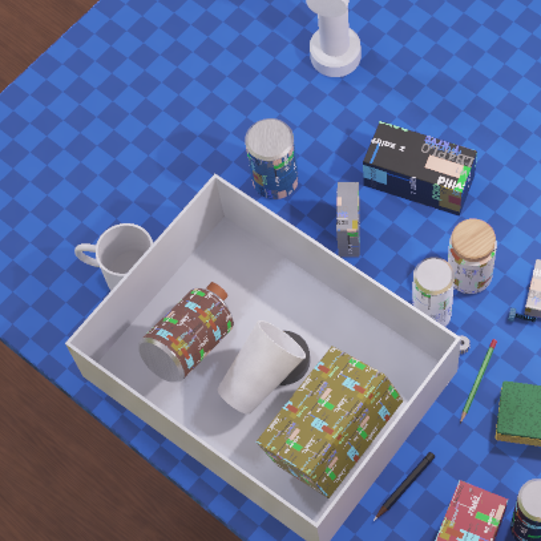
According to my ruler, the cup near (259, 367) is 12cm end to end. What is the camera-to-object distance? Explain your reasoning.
Physical span = 12.0 cm (from the question)
Endpoints: (224, 400), (286, 334)
Span in pixels = √((286 - 224)² + (400 - 334)²) = 91 px
Focal length ≈ 1480 px
Distance = focal length · physical span / span in pixels = 1480 · 12.0 / 91 = 195.2 cm
